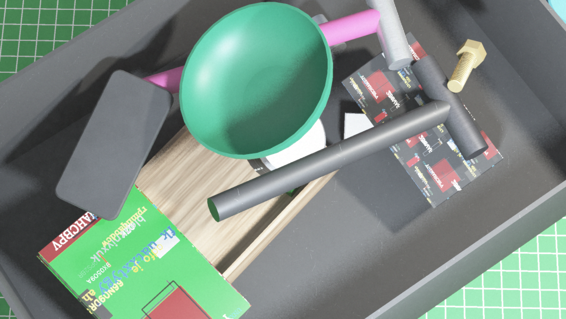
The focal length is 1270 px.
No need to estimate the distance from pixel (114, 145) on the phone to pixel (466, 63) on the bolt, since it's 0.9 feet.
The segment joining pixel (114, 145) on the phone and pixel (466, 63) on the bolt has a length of 0.9 feet.
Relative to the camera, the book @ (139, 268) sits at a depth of 3.2 feet.
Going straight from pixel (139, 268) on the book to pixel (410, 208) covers 0.7 feet.
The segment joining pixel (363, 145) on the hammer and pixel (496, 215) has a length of 0.5 feet.
